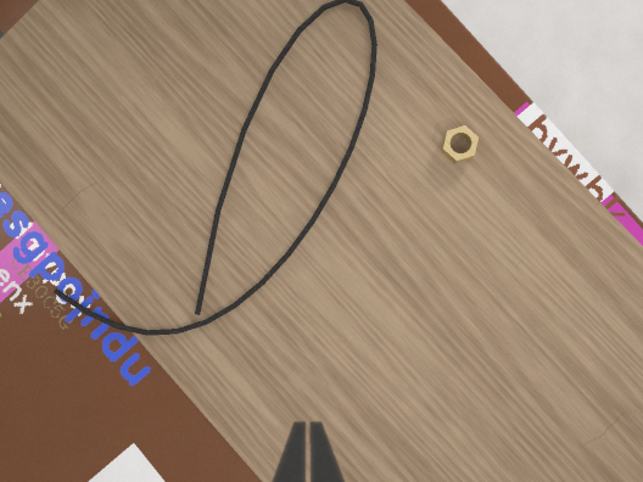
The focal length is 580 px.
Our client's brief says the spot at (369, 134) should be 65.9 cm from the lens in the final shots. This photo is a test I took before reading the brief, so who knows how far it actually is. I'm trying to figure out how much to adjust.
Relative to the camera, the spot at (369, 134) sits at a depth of 37.4 cm.
